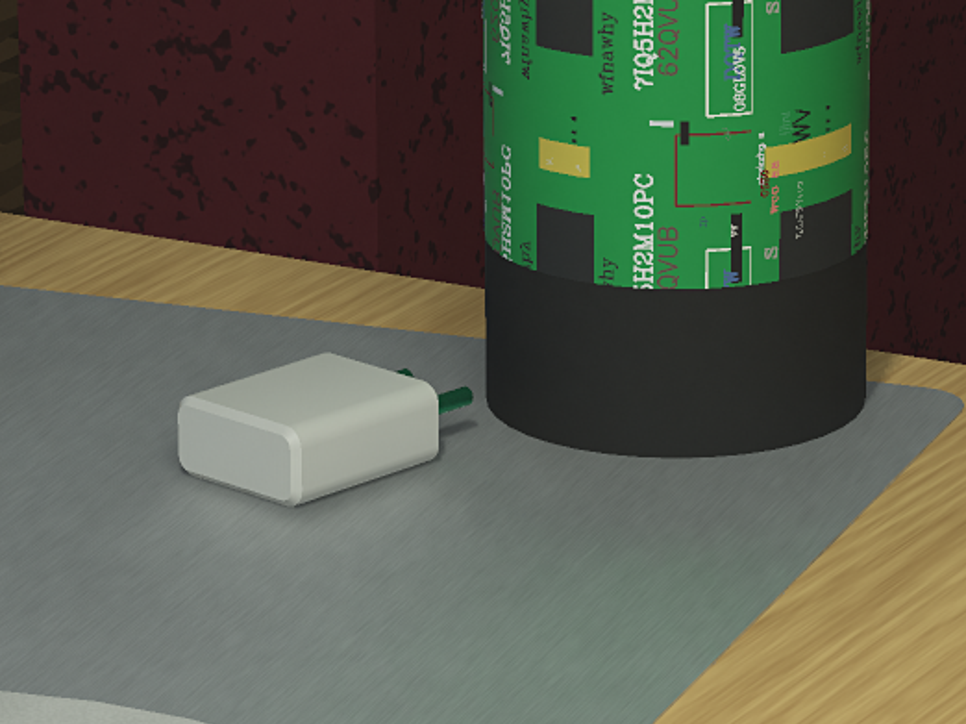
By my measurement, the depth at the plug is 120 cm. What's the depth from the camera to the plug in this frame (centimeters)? 120 cm from the camera.
